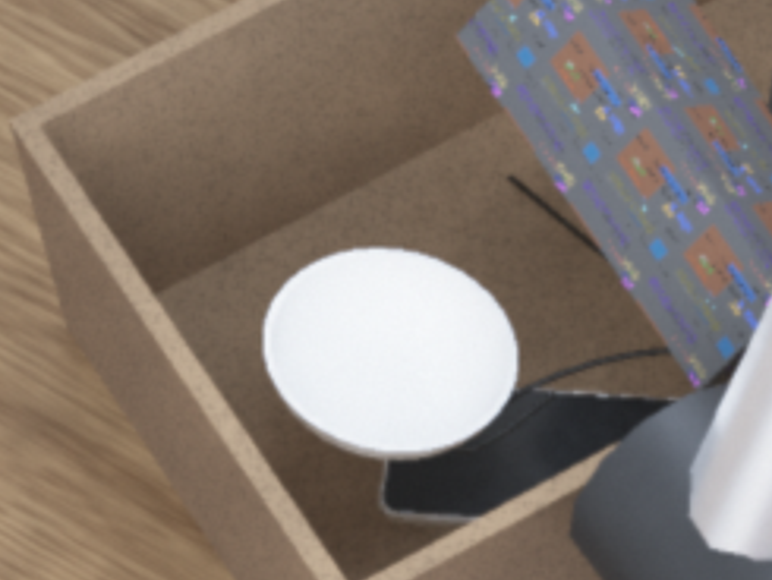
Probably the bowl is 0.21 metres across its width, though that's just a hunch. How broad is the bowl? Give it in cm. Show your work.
Depth ~ 287.0 cm
Edges: (266, 354), (515, 354)
Size in pixels = 515 - 266 = 249 px
Focal length ~ 6450 px
Physical size = depth * size in pixels / focal length = 287.0 * 249 / 6450 = 11.1 cm
